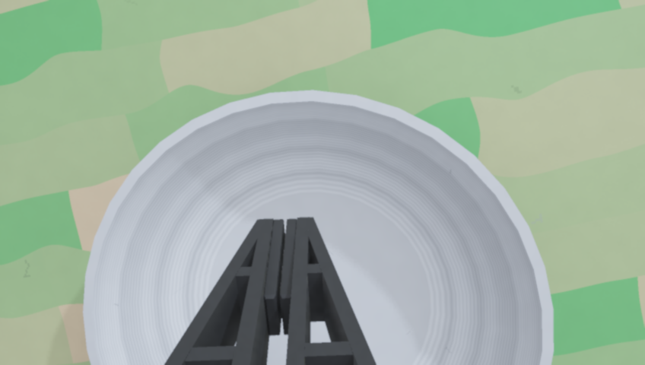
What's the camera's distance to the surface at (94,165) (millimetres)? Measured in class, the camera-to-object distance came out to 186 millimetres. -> 186 millimetres
